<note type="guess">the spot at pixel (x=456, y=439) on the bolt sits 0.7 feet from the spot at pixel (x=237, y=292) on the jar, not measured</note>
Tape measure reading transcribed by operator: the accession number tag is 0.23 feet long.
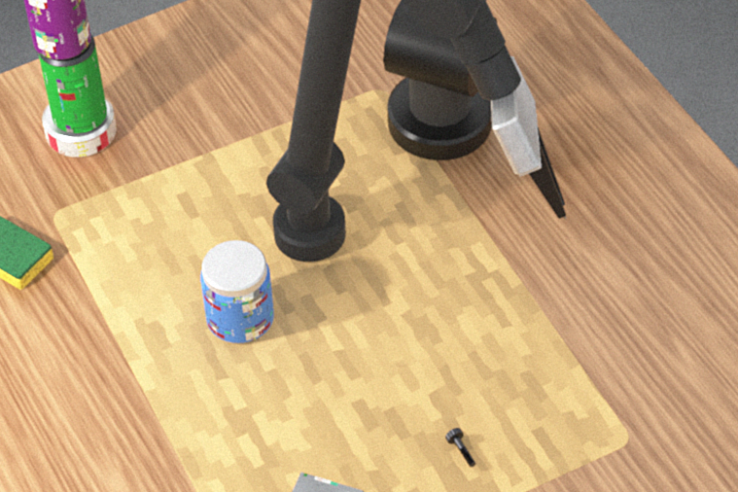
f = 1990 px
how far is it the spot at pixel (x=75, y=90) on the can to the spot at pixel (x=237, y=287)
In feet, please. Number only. 1.1
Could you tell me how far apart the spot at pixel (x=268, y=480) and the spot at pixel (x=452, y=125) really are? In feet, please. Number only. 1.7
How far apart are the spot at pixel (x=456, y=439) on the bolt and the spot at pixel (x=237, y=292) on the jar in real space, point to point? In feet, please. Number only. 0.9
